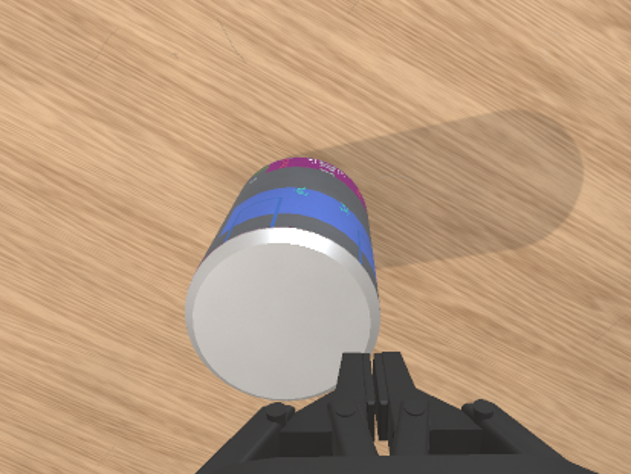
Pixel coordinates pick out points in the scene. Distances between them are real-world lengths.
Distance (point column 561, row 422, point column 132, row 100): 32.2 cm
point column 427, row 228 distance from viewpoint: 31 cm
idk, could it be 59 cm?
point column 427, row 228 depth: 31 cm
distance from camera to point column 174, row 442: 37.5 cm
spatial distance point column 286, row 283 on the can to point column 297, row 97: 12.1 cm
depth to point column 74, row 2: 27.2 cm
